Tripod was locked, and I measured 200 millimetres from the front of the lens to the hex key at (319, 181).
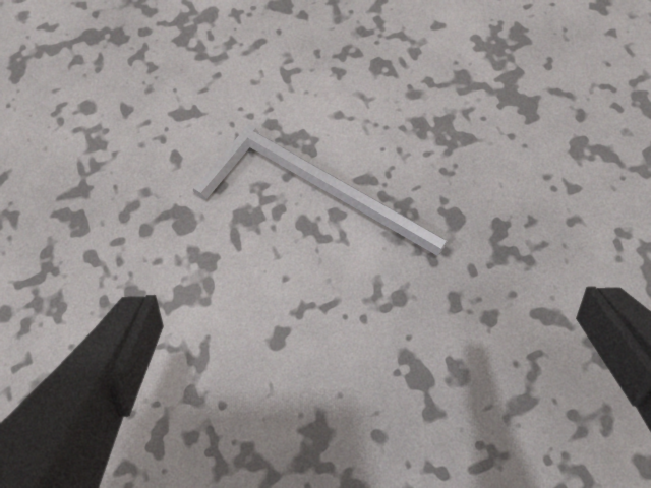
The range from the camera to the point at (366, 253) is 194 millimetres.
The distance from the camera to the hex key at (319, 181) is 200 millimetres.
